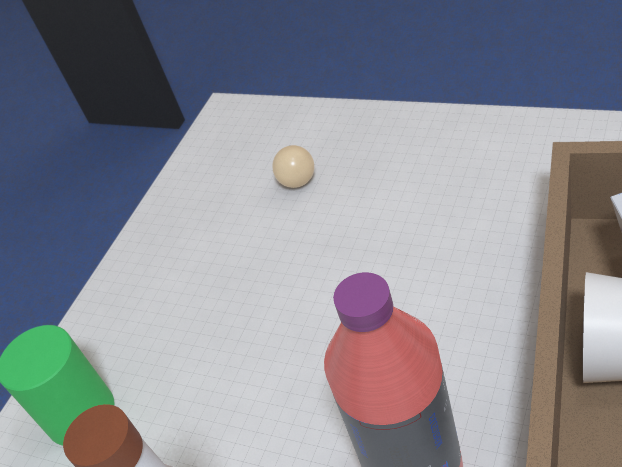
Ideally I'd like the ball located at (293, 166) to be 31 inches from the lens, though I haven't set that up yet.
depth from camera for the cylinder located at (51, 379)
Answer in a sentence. The camera is separated from the cylinder located at (51, 379) by 23 inches.
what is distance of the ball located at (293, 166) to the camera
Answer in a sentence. Along the camera's viewing axis, the ball located at (293, 166) is 30 inches out.
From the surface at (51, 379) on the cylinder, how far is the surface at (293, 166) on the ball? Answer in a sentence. The straight-line distance between the surface at (51, 379) on the cylinder and the surface at (293, 166) on the ball is 12 inches.
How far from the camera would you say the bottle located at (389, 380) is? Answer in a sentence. Measured from the camera, the bottle located at (389, 380) is 18 inches away.
